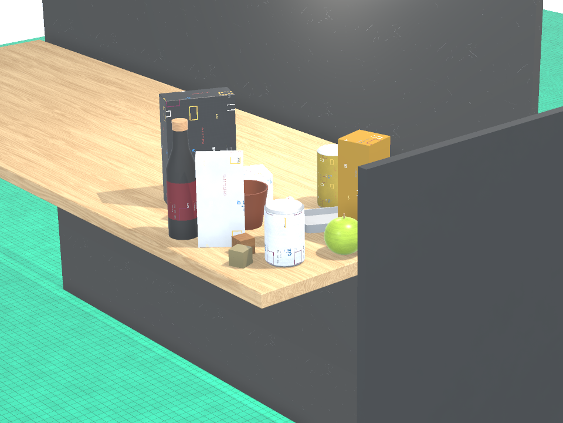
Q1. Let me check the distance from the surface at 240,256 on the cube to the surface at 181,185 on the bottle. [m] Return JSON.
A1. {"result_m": 0.2}

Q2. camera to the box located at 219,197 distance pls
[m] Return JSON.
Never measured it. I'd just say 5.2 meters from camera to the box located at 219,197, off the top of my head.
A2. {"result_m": 2.8}

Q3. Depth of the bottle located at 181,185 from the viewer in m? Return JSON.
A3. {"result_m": 2.8}

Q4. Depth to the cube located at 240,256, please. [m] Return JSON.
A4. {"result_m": 2.7}

